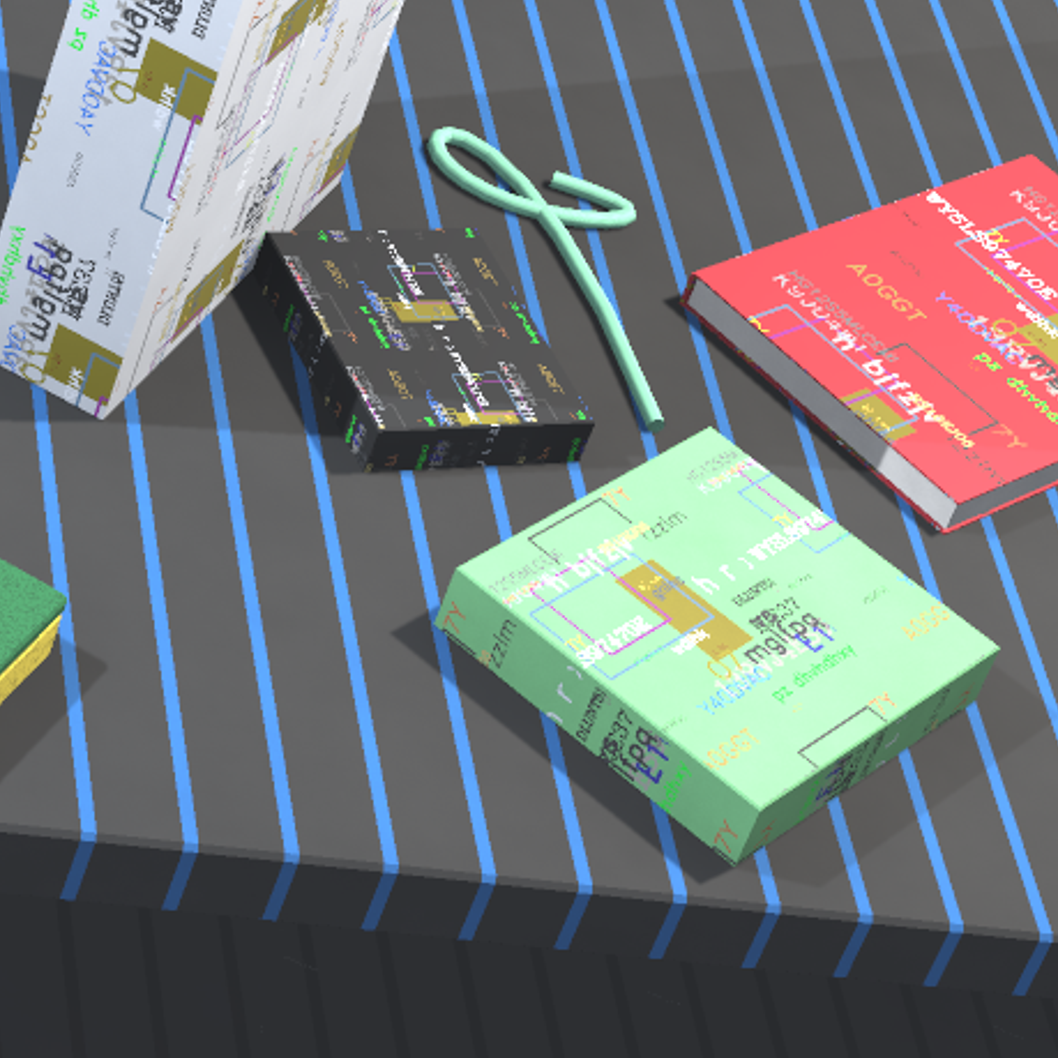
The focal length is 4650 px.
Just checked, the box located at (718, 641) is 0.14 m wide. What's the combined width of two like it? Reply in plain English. That comes to 0.28 m.
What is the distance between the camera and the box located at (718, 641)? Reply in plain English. It's 1.56 m away.
